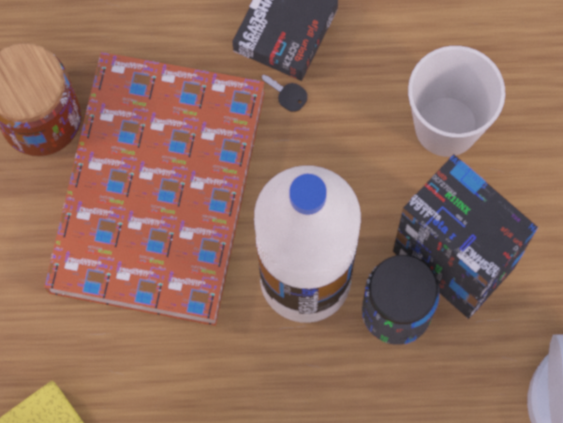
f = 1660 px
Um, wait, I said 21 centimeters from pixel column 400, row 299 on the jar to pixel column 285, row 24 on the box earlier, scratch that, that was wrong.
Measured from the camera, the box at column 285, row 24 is 164 centimeters away.
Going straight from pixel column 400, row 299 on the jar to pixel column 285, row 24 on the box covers 32 centimeters.
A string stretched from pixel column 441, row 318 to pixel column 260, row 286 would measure 18 centimeters.
